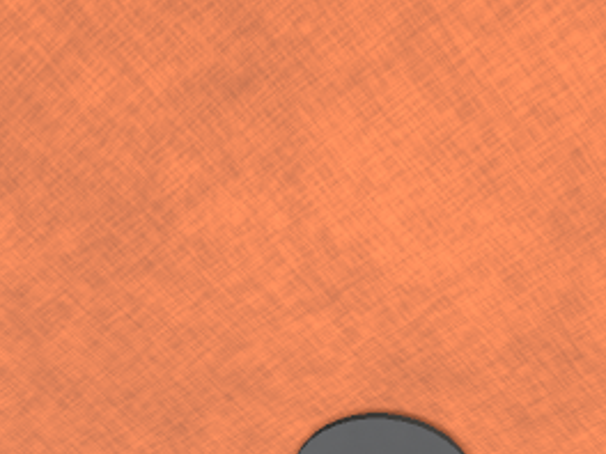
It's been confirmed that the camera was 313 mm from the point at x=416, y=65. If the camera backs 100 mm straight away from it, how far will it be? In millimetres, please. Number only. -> 413
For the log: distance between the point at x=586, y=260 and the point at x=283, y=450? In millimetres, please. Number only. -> 188
